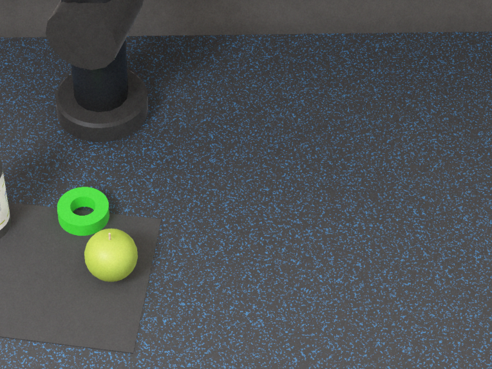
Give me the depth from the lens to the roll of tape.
Roughly 1.47 m.
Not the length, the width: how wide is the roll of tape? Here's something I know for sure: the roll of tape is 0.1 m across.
0.1 m.
